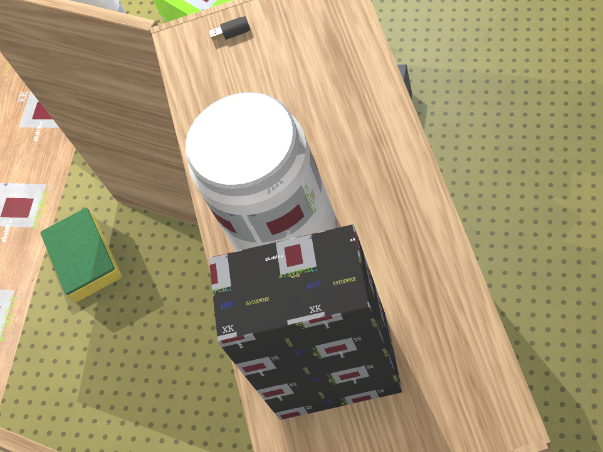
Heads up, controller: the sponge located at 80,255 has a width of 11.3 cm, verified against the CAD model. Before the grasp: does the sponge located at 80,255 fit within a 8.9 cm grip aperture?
No
